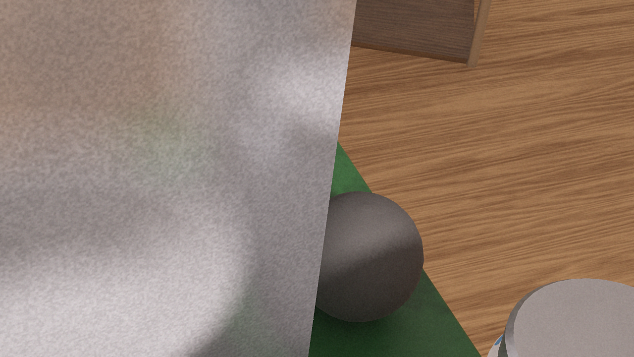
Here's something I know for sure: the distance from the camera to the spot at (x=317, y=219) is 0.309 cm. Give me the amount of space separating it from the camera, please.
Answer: 0.309 cm can't be right. It looks like about 0.309 m.
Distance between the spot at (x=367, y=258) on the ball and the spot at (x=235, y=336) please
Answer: 0.103 m.
